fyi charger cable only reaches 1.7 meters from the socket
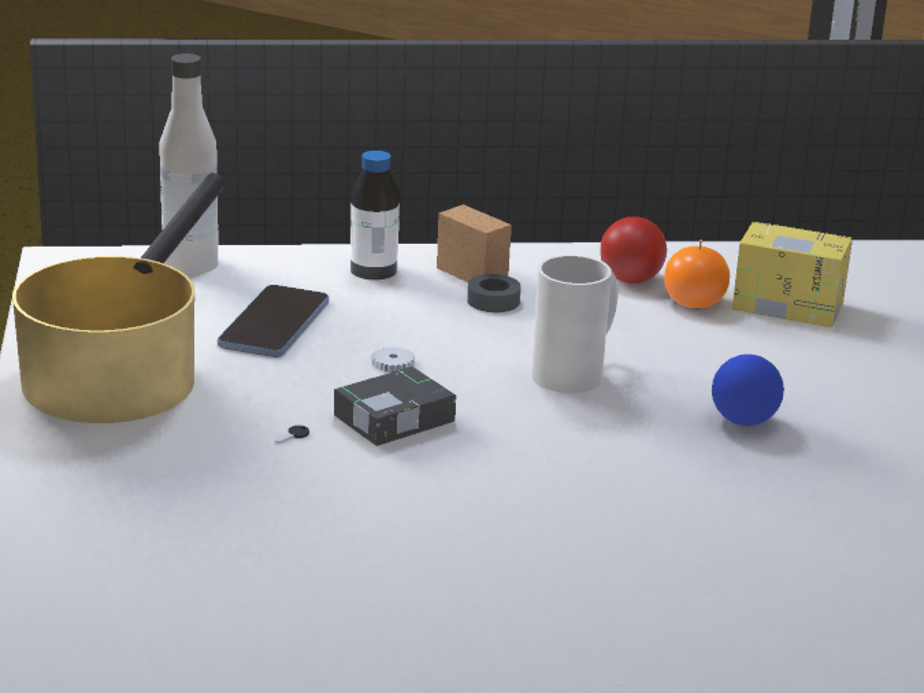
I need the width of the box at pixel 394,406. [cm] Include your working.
Distance ≈ 185.8 cm
Edges: (343, 421), (447, 390)
Size in the image = √((447 − 343)² + (421 − 390)²) = 109 px
Focal length ≈ 2000 px
Actual size = distance × size in the image / focal length = 185.8 × 109 / 2000 = 10.1 cm
